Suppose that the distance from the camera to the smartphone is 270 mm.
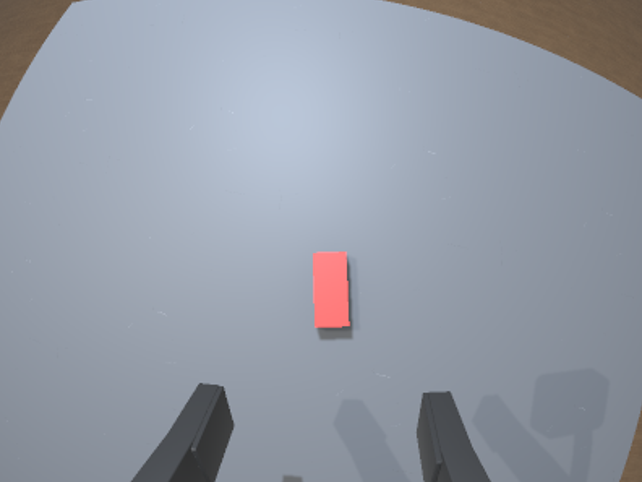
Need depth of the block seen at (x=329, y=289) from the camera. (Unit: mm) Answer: approx. 219 mm
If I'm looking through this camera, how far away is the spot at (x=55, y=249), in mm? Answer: approx. 253 mm
